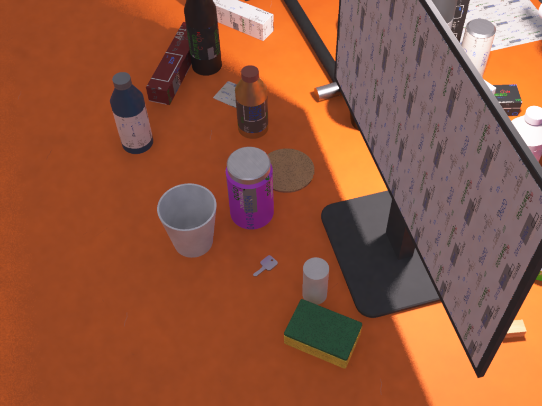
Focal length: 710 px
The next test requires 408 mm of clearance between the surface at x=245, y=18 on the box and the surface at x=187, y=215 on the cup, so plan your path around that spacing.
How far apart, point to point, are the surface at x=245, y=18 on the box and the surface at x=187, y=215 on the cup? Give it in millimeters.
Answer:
492
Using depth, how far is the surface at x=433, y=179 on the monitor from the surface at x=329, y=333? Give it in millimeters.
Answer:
289
